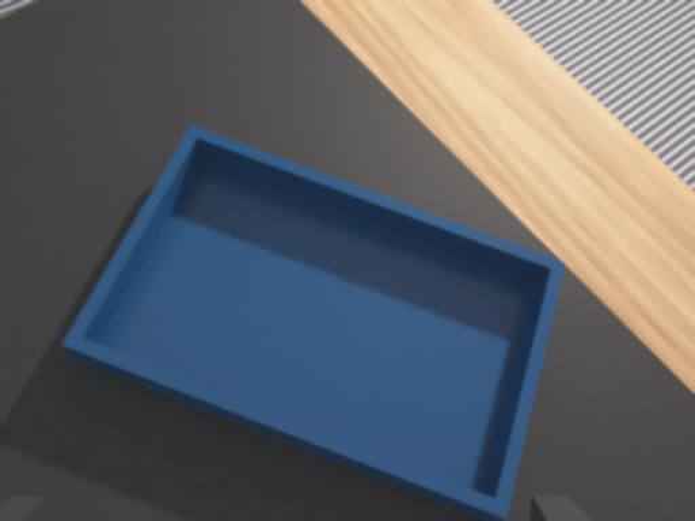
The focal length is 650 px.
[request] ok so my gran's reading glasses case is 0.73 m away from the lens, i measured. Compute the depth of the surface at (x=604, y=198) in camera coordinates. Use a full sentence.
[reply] Relative to the camera, the surface at (x=604, y=198) sits at a depth of 0.477 m.
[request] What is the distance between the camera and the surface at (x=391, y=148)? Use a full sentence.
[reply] The distance between the lens and the surface at (x=391, y=148) is 0.475 m.
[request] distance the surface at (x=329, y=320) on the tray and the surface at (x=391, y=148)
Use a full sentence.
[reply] Going straight from the surface at (x=329, y=320) on the tray to the surface at (x=391, y=148) covers 0.143 m.
